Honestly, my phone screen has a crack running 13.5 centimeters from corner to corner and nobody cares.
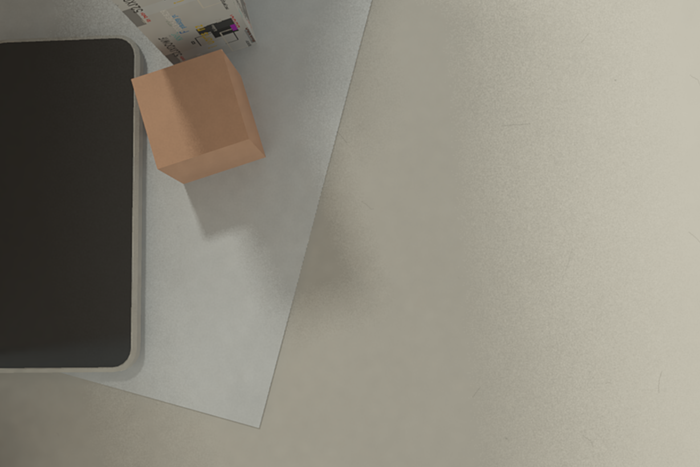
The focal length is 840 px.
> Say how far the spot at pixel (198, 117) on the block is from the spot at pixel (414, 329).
About 12.5 centimeters apart.
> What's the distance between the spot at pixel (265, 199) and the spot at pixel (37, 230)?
roughly 9.9 centimeters
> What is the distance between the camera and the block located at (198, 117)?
Depth: 33.3 centimeters.
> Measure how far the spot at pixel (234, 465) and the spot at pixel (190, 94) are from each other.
Somewhere around 15.6 centimeters.
